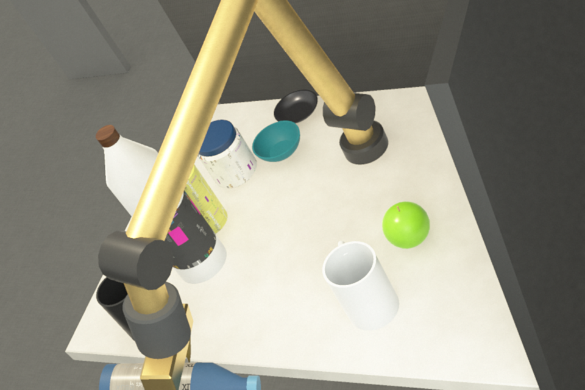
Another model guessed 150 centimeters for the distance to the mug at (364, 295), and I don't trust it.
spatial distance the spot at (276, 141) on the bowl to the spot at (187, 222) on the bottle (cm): 29.7
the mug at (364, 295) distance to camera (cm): 117.3
